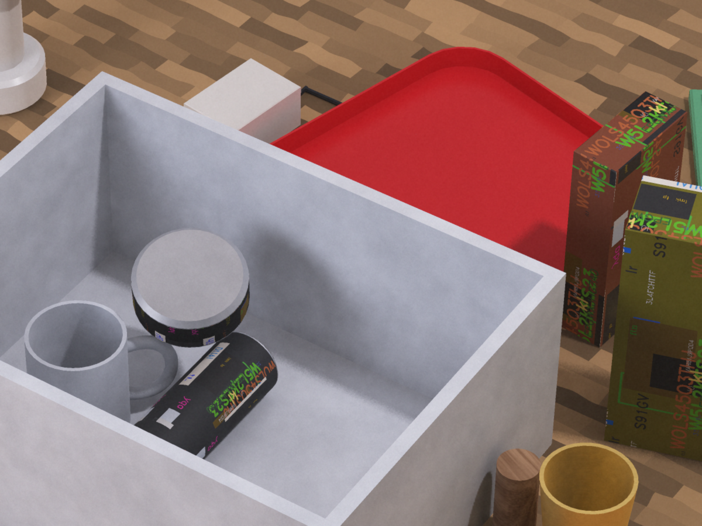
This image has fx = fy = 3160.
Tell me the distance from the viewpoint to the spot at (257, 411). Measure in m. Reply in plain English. Around 2.33 m.
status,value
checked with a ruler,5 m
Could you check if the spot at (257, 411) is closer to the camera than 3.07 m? No.
